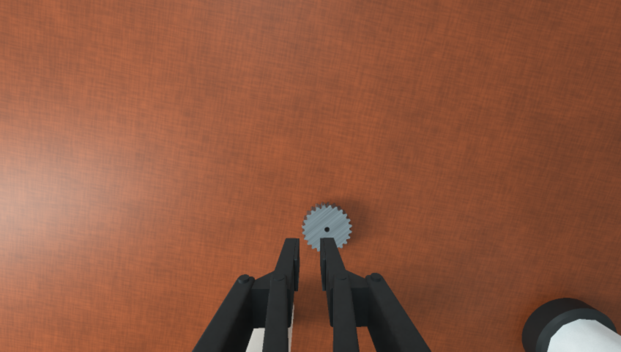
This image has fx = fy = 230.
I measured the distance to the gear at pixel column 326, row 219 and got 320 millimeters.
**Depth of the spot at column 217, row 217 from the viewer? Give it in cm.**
33.9 centimeters

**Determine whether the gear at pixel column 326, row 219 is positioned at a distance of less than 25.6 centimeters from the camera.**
no

